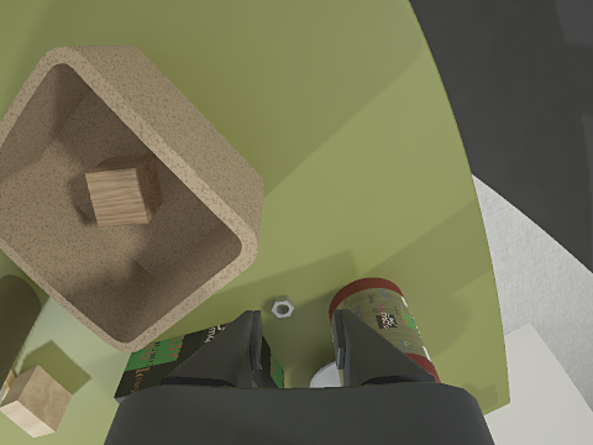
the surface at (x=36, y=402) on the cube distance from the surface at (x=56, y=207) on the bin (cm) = 24.3
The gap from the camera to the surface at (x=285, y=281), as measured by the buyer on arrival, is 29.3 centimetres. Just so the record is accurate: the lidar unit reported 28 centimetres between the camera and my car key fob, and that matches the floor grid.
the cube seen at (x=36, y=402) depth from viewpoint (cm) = 30.6
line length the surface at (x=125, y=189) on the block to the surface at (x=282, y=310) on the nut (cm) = 15.8
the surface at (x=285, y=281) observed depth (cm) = 29.3
